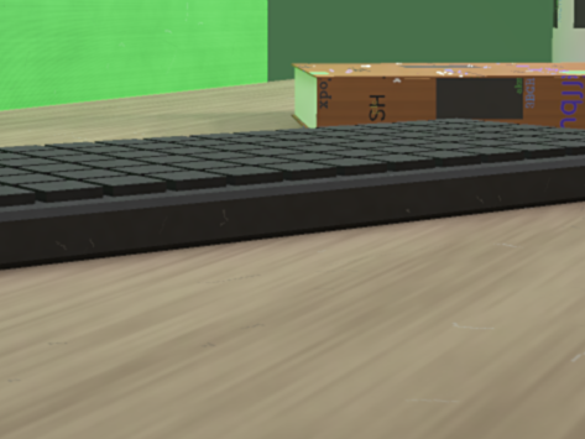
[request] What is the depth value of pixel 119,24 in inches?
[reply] 43.6
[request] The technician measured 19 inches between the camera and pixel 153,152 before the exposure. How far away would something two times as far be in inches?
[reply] 38
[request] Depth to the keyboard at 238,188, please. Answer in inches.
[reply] 16.3
